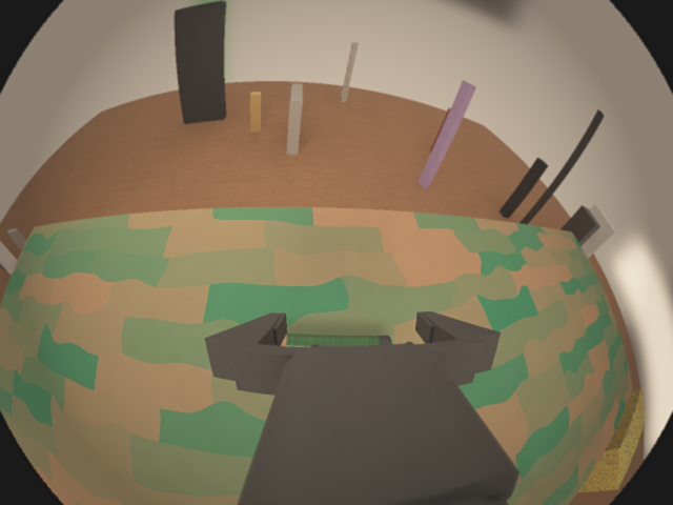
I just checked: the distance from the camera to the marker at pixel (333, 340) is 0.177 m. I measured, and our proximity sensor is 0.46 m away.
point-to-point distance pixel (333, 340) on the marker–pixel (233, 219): 0.182 m
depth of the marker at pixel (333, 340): 0.177 m
